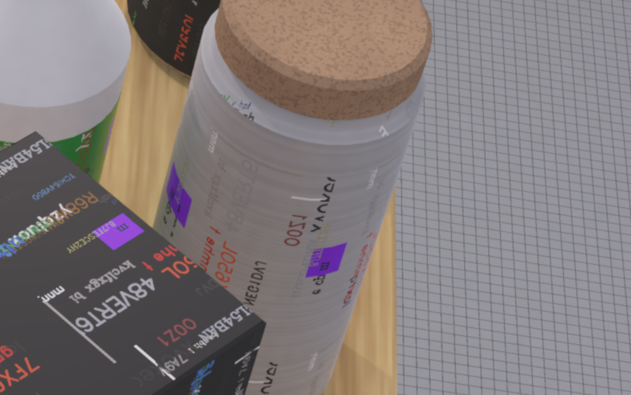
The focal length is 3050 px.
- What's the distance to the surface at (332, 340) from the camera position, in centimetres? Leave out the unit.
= 89.4
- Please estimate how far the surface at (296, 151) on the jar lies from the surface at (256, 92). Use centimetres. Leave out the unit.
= 2
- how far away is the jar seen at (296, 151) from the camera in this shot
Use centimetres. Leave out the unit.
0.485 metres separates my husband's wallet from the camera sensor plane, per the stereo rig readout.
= 82.4
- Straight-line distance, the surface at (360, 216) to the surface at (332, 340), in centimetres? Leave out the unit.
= 5.6
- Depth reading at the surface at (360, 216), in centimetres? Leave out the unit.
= 85.2
